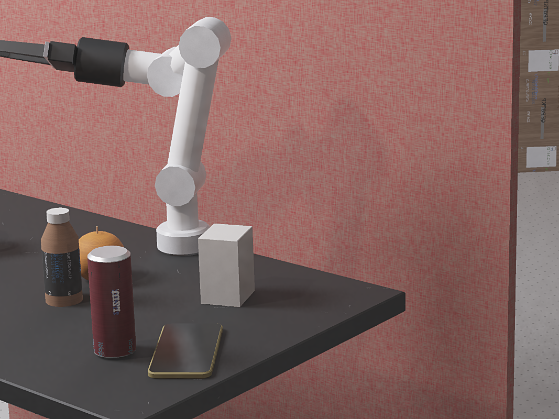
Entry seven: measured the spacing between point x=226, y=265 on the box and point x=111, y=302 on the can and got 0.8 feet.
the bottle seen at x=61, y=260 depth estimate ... 7.7 feet
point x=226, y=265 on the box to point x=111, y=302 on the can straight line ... 0.8 feet
